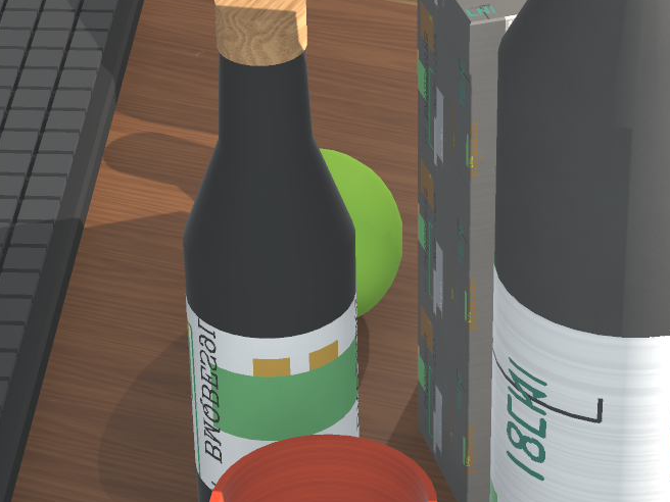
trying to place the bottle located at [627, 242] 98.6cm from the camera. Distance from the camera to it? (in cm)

81.3cm.

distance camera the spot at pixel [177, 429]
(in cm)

105.2cm.

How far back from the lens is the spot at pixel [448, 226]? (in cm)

95.3cm.

